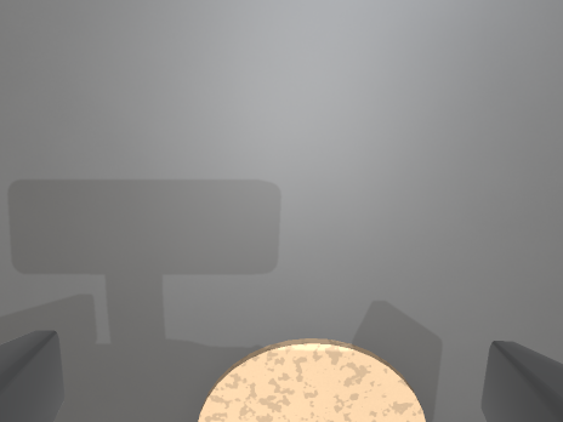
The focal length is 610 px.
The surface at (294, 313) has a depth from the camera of 22.4cm.
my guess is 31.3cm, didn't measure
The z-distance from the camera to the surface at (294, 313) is 22.4cm.
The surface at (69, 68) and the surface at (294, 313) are 11.4cm apart.
